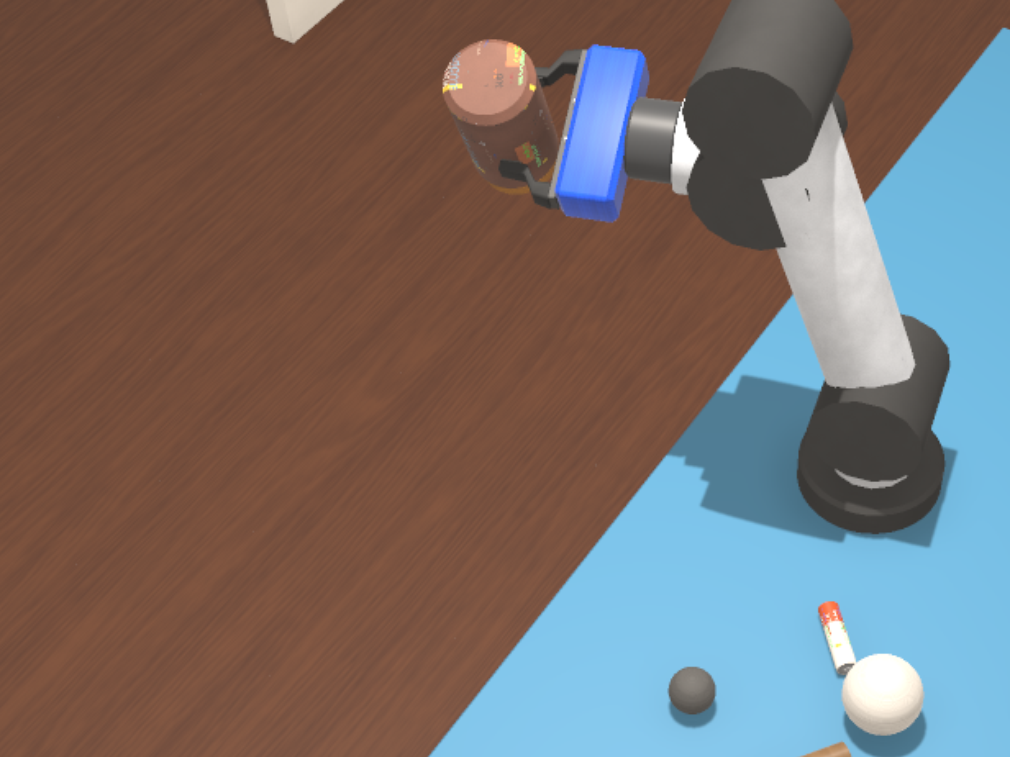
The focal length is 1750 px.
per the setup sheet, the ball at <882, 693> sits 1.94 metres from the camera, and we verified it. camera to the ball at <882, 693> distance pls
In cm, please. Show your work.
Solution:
Distance = 194.0 cm, as given
So the depth is 194.0 cm.
